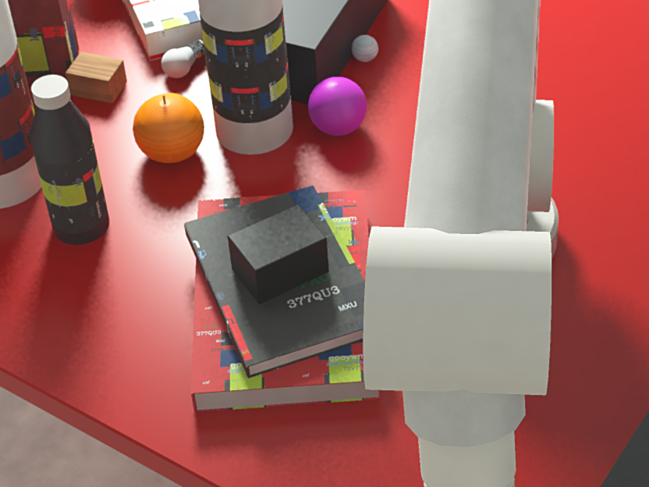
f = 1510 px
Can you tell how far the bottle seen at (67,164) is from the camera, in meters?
Relative to the camera, the bottle seen at (67,164) sits at a depth of 1.3 m.
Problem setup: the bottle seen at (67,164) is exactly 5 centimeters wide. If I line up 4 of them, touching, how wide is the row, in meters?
That comes to 0.2 m.
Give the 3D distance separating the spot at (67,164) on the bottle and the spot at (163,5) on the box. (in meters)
The straight-line distance between the spot at (67,164) on the bottle and the spot at (163,5) on the box is 0.31 m.
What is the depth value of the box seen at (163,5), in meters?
Seen from the camera, the box seen at (163,5) lies at a depth of 1.55 m.
